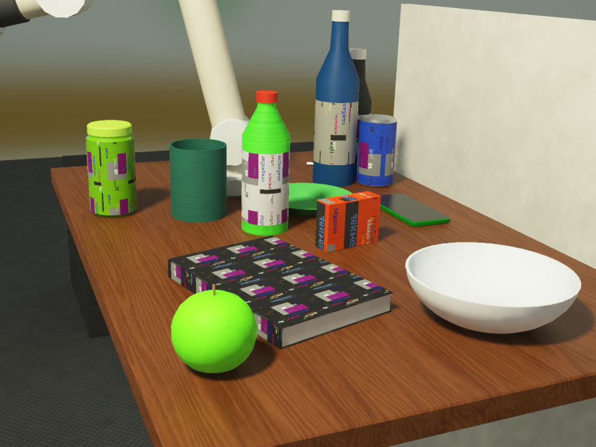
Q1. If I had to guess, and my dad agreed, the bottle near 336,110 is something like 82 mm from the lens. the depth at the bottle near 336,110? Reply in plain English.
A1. I'd estimate 1293 mm.

